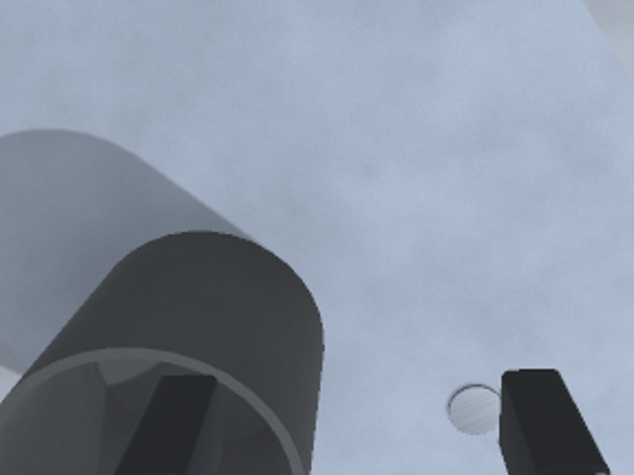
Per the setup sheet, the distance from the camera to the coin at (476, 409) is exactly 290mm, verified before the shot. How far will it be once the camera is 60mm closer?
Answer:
That comes to 230mm.
